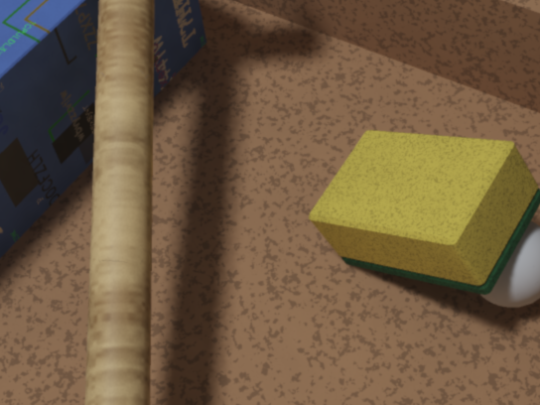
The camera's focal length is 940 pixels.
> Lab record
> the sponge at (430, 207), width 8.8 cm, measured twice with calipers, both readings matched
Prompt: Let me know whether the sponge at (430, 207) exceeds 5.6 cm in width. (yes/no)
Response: yes

